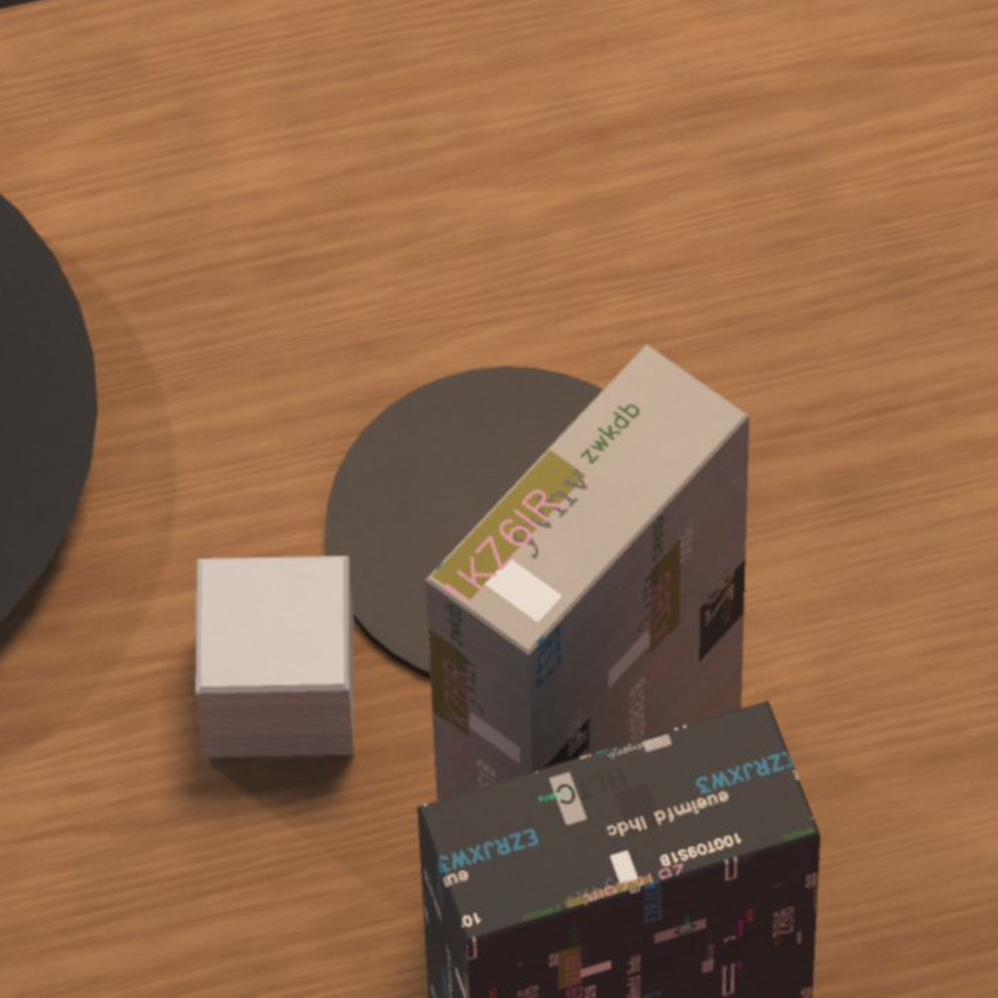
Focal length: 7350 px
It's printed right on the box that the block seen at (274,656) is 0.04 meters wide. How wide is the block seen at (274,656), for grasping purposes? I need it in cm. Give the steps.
Real span = 4.0 cm (as stated)
So the width is 4.0 cm.
